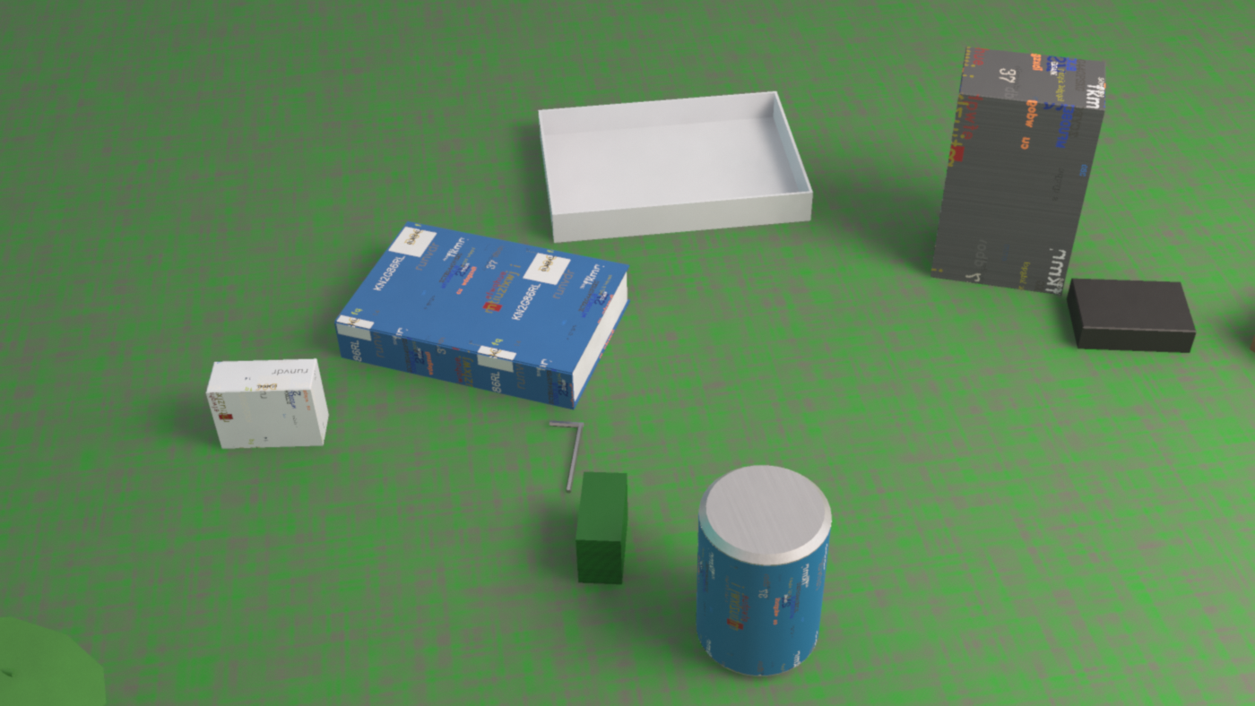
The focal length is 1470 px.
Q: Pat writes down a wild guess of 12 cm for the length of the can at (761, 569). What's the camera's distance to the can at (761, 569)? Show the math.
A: True size ≈ 12.6 cm
Edge pixels: (760, 676), (766, 465)
Size in pixels = √((766 − 760)² + (676 − 465)²) = 211 px
Depth = focal length × true size ÷ size in pixels = 1470 × 12.6 ÷ 211 = 87.8 cm
